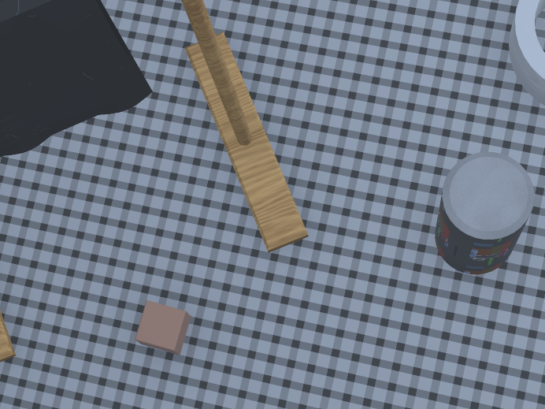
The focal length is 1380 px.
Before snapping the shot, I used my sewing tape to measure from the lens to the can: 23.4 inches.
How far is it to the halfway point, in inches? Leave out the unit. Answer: 11.7
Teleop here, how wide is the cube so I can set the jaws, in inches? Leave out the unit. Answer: 0.9
